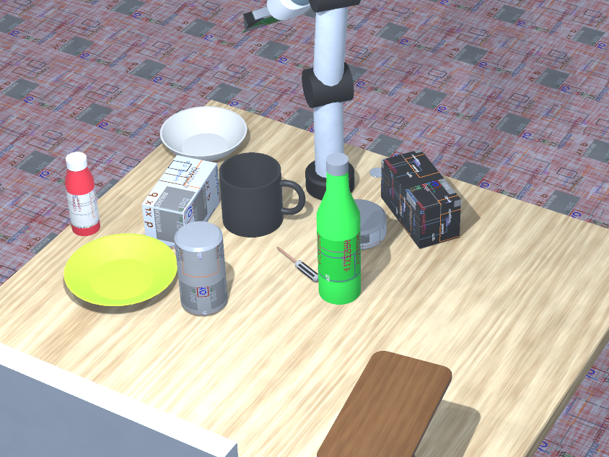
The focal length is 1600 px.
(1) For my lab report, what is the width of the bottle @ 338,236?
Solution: I'd estimate 0.06 meters.
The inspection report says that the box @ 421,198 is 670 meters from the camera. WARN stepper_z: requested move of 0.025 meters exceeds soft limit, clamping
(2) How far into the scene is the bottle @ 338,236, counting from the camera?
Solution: It's about 2.18 meters away.
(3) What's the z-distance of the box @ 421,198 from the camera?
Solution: I think there's been a mix-up: it looks like 2.33 meters, not 670 meters.
